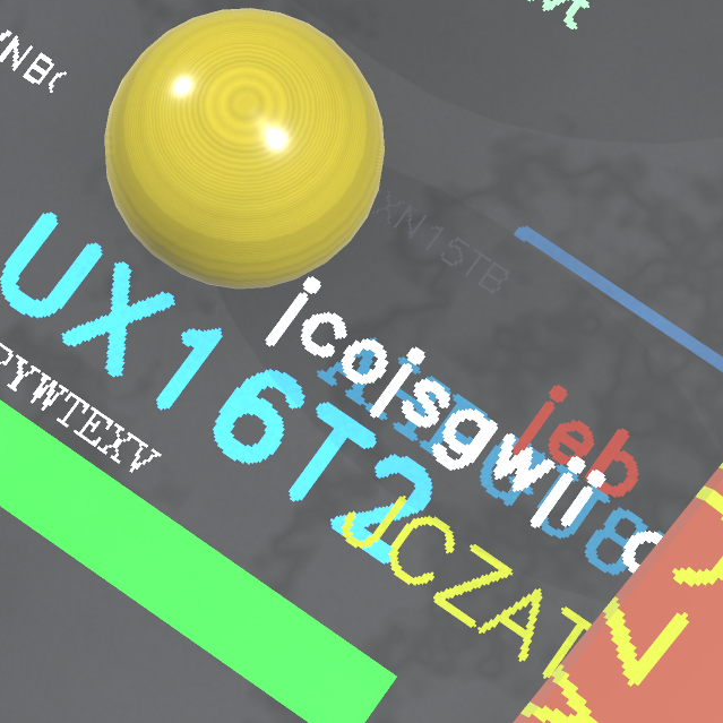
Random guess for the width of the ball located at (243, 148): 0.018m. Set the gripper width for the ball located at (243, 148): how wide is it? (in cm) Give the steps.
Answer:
Depth ≈ 57.6 cm
Edges: (142, 244), (345, 53)
Span in the image = √((345 − 142)² + (244 − 53)²) = 279 px
Focal length ≈ 4110 px
True span = depth × span in the image ÷ focal length = 57.6 × 279 ÷ 4110 = 3.9 cm
